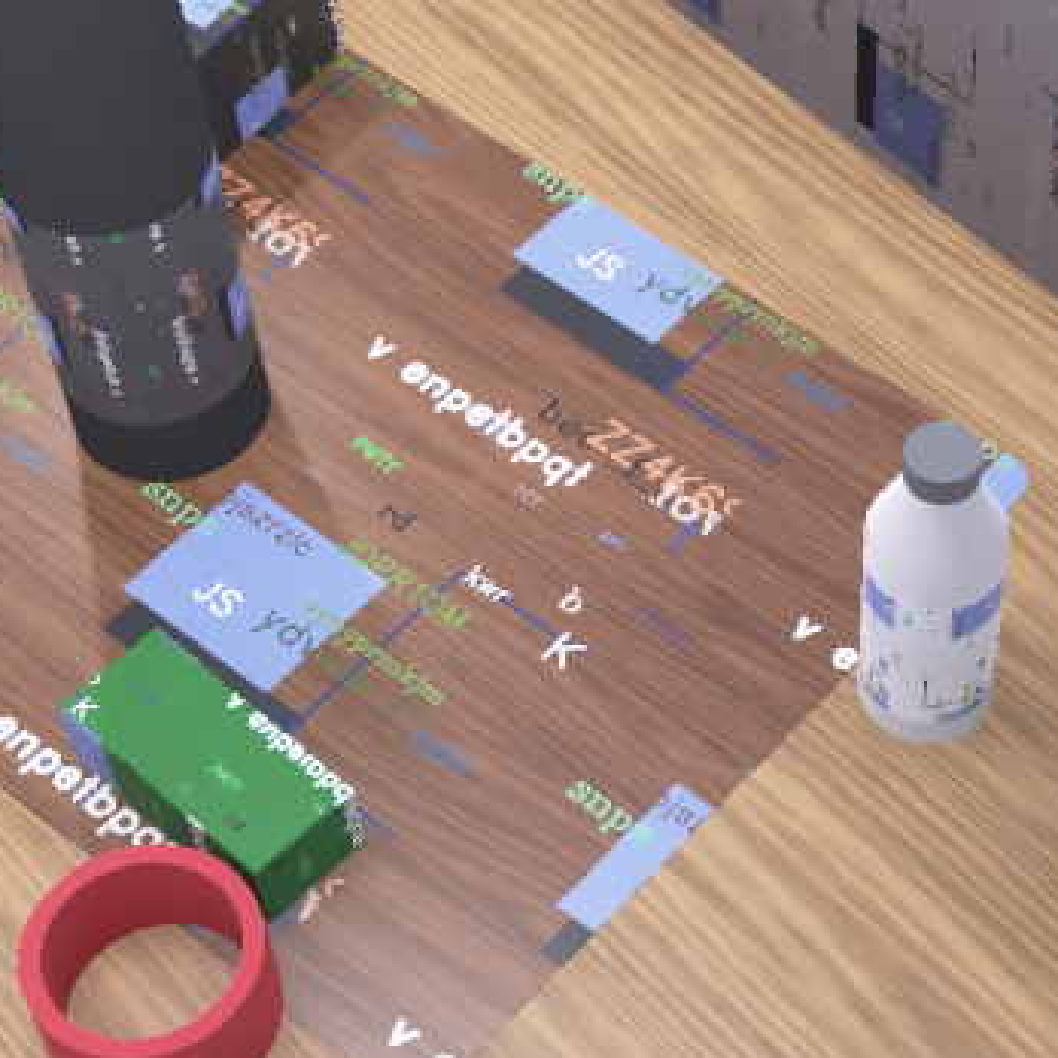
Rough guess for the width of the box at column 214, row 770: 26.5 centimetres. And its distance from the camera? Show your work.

Real span ≈ 6.1 cm
Edges: (162, 831), (260, 715)
Apparent span = √((260 − 162)² + (831 − 715)²) = 152 px
Focal length ≈ 2860 px
Distance = focal length × real span ÷ apparent span = 2860 × 6.1 ÷ 152 = 114.8 cm
